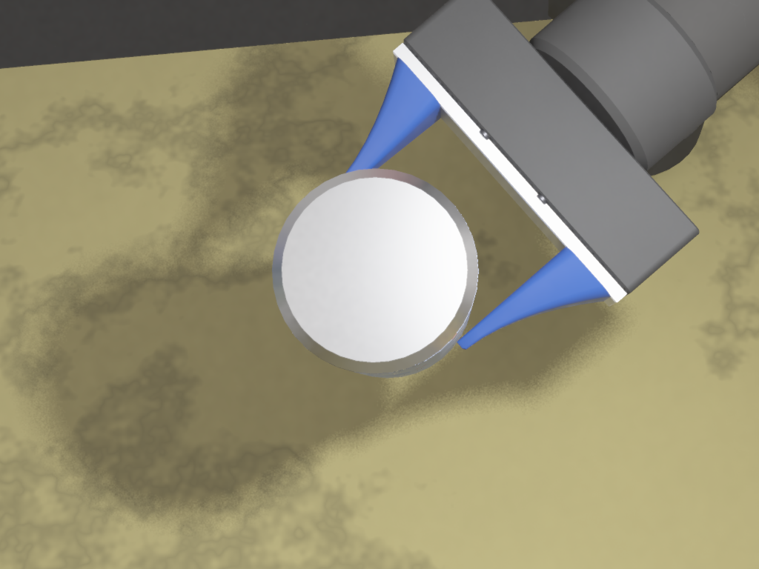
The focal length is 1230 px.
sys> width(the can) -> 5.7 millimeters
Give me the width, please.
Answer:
That 5.7 millimeters doesn't fit this picture. I'd estimate 73 millimeters.
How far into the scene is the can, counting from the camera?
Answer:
about 438 millimeters
